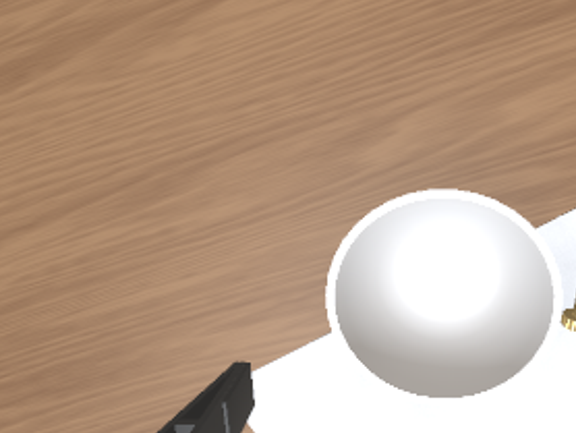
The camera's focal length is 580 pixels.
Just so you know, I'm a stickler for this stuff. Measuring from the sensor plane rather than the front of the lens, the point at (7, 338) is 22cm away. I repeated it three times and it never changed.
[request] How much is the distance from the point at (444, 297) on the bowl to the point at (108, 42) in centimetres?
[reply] about 12.1cm
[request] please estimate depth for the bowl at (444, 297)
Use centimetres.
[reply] about 17.1cm
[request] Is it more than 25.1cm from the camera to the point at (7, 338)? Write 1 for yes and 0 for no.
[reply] 0
